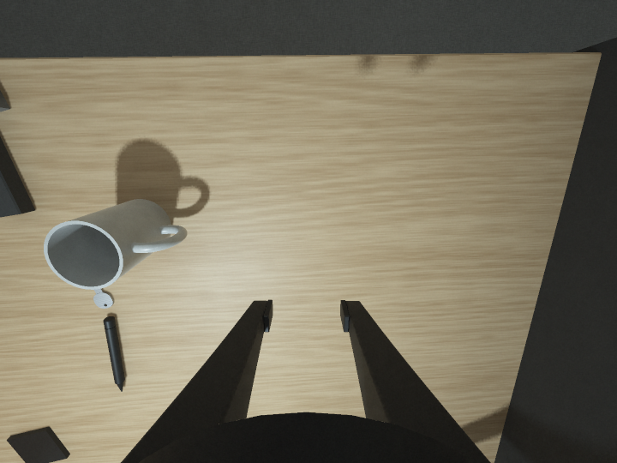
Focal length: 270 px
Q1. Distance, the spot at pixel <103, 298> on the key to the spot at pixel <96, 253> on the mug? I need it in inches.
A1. 4.2

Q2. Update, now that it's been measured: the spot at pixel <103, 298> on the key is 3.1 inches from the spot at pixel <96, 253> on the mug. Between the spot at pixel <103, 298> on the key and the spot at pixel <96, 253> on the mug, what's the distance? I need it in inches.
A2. 3.1

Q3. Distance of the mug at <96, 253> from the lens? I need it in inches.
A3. 8.4

